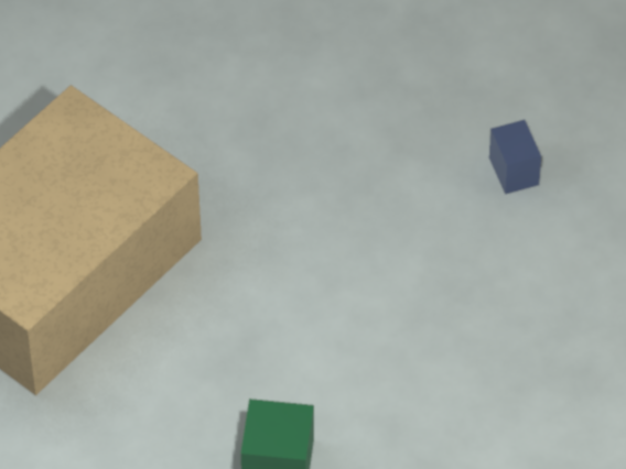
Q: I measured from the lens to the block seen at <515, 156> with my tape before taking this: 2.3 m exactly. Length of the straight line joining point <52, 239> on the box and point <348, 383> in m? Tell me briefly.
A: Straight line: 0.2 m.
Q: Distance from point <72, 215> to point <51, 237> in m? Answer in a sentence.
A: It comes to 0.02 m.
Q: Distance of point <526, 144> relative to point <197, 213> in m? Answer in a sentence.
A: I get 0.21 m.
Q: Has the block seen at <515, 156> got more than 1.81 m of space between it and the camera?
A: yes
